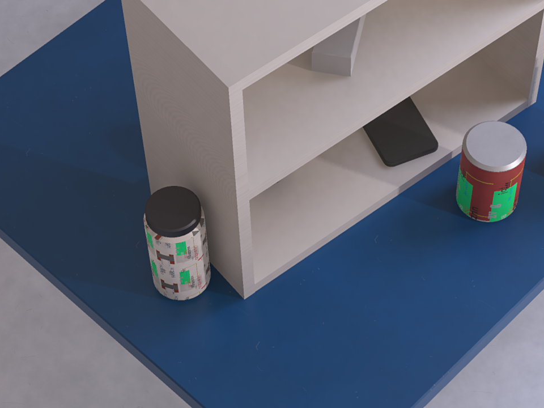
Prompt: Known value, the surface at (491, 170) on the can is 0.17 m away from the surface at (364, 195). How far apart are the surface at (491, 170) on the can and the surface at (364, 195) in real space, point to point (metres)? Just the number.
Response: 0.17

